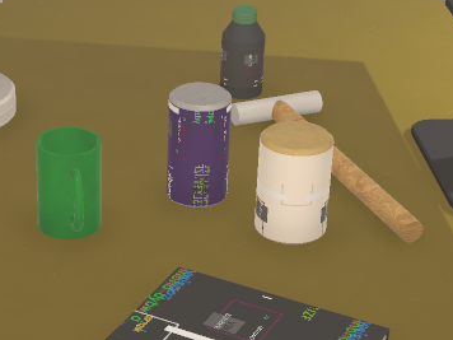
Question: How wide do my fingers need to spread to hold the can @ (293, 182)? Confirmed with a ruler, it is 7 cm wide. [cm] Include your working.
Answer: Actual span = 7.0 cm (given)
There's nothing to calculate: the width is 7.0 cm.
